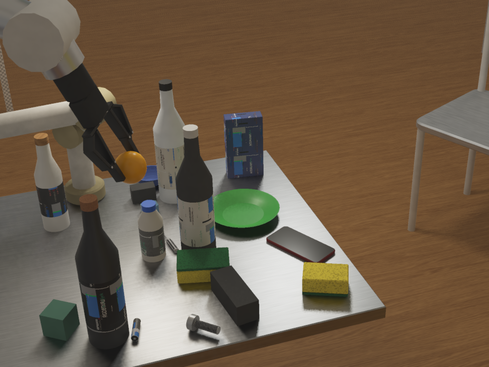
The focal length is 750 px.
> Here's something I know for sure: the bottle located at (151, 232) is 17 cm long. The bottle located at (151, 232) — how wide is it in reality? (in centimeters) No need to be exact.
6 cm.
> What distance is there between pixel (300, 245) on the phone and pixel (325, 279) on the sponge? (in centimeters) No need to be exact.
21 cm.
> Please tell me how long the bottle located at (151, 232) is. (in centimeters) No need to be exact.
17 cm.
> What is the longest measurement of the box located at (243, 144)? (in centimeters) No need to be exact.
21 cm.
